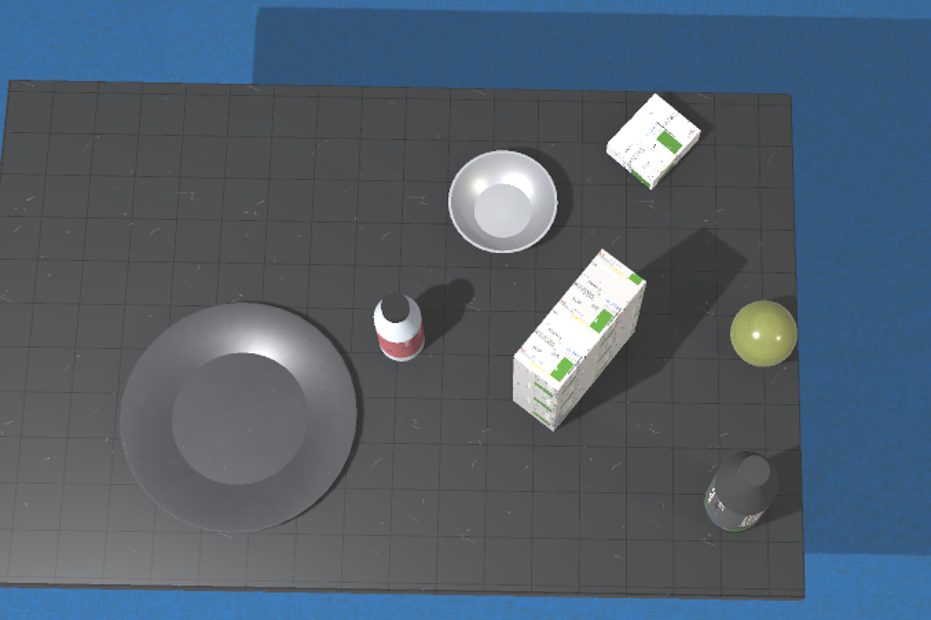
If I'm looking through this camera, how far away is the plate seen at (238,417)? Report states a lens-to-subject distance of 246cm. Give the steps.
Depth ~ 246.0 cm (from the question)
Answer: 246.0 cm
